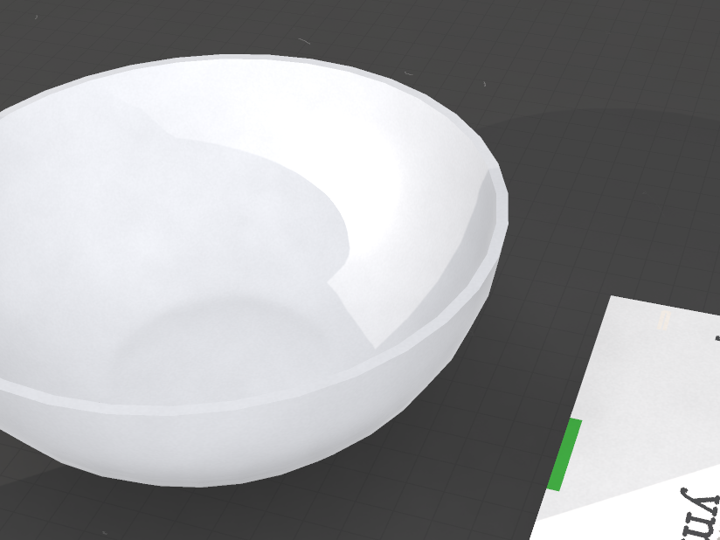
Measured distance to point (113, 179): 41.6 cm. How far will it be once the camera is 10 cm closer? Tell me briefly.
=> That would be 31.6 cm.
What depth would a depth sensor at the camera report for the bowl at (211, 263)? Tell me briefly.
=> Relative to the camera, the bowl at (211, 263) sits at a depth of 42 cm.
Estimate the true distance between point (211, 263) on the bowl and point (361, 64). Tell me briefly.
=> The 3D distance between point (211, 263) on the bowl and point (361, 64) comes to 14.2 cm.
